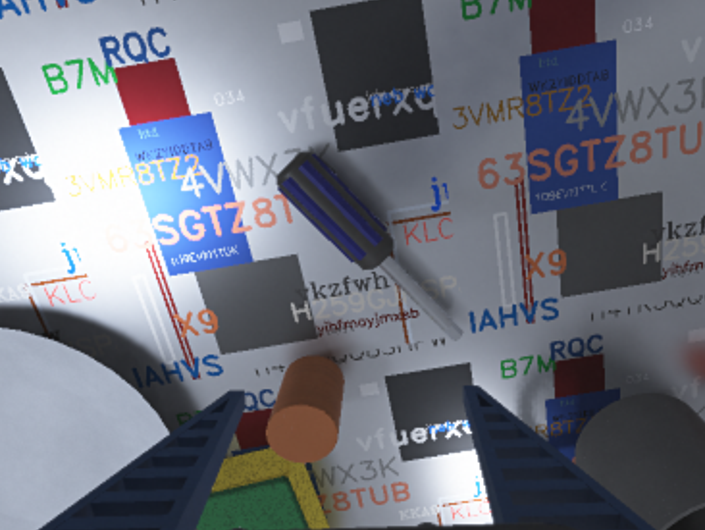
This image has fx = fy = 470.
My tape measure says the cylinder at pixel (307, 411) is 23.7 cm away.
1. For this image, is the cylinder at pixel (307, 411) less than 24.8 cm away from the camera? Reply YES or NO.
YES
